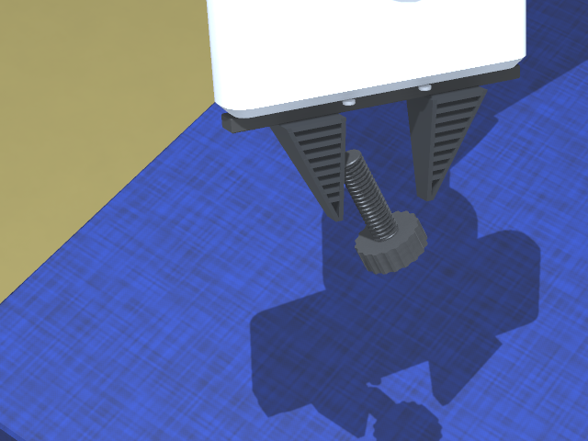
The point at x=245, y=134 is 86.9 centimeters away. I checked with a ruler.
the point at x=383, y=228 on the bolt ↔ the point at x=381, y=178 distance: 26.6 centimeters
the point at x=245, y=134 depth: 86.9 centimeters
